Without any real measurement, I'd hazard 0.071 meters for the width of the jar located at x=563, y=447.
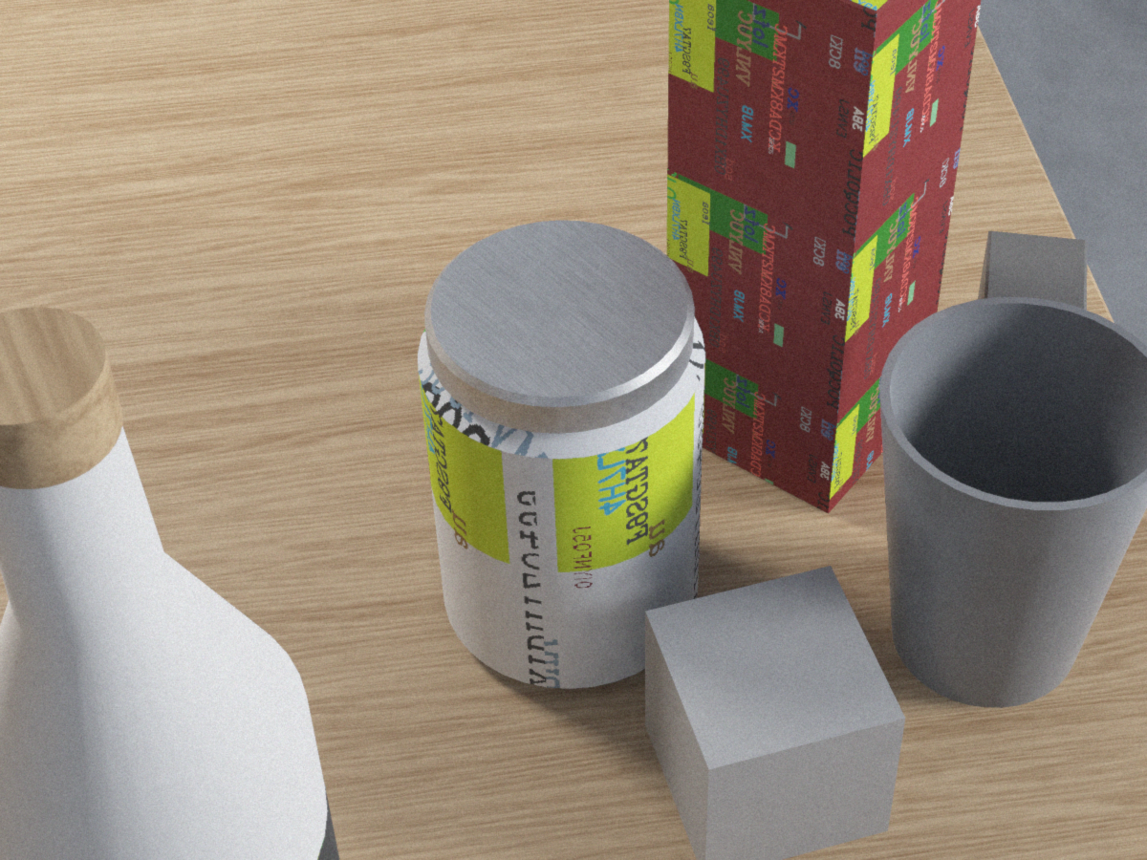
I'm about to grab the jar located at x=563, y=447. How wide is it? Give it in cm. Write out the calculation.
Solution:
Depth ≈ 63.9 cm
Endpoints: (427, 450), (700, 458)
Size in pixels = √((700 - 427)² + (458 - 450)²) = 273 px
Focal length ≈ 2080 px
Real size = depth · size in pixels / focal length = 63.9 · 273 / 2080 = 8.4 cm
